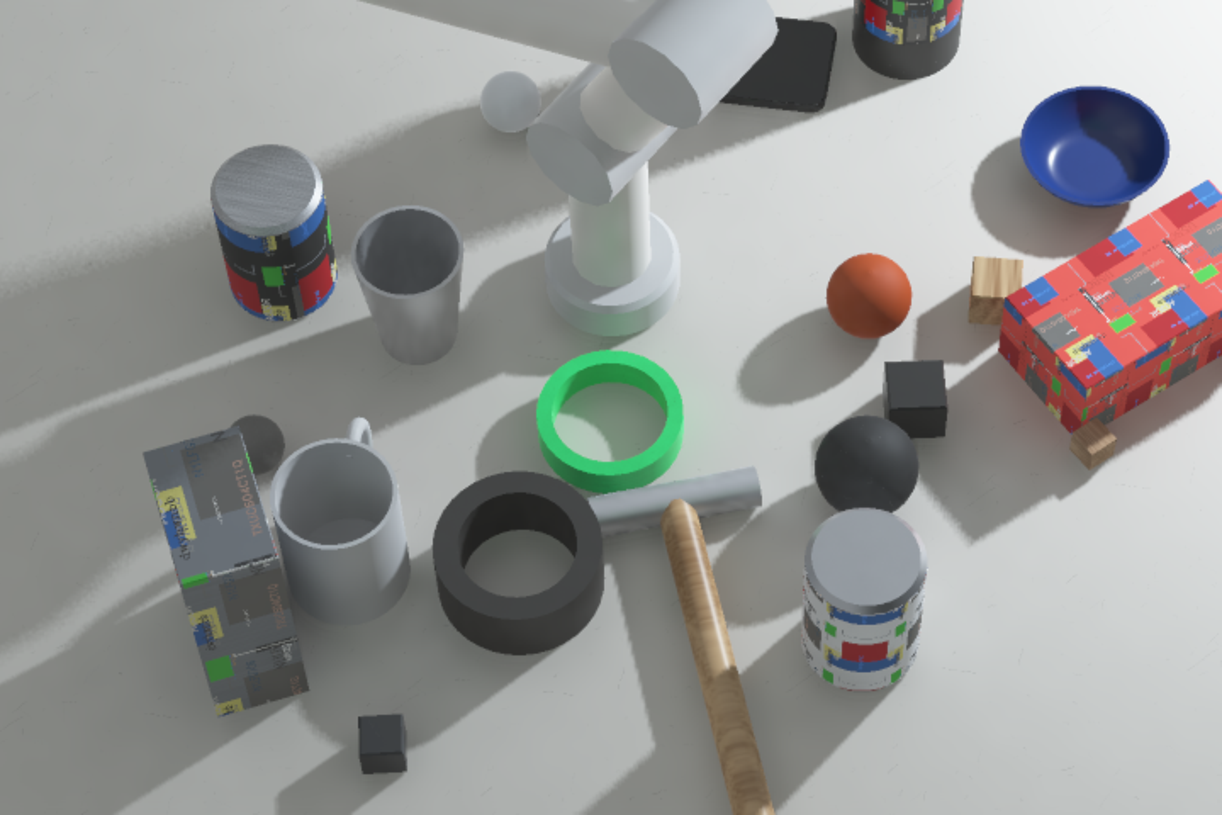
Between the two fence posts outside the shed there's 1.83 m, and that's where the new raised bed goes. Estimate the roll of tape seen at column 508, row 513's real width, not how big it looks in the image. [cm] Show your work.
Distance ≈ 208.5 cm
Edge pixels: (435, 562), (603, 562)
Apparent size = 603 − 435 = 168 px
Focal length ≈ 3310 px
Actual size = distance × apparent size / focal length = 208.5 × 168 / 3310 = 10.6 cm
